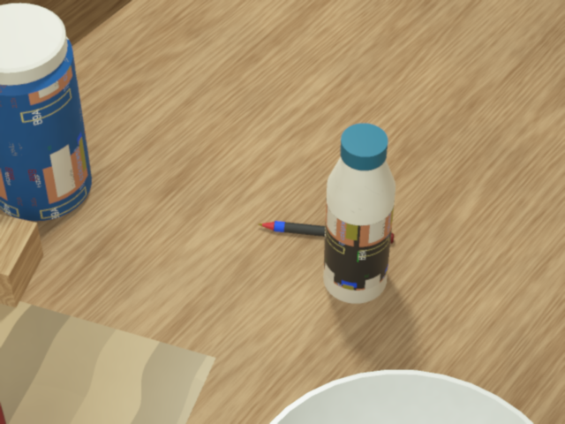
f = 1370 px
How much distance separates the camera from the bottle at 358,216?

That's 89.1 cm.

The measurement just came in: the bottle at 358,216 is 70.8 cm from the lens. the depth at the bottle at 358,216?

70.8 cm, going by the figure you gave.

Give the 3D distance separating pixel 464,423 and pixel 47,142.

It comes to 27.3 cm.

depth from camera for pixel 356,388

66.4 cm.

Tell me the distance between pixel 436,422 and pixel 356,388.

It comes to 4.5 cm.

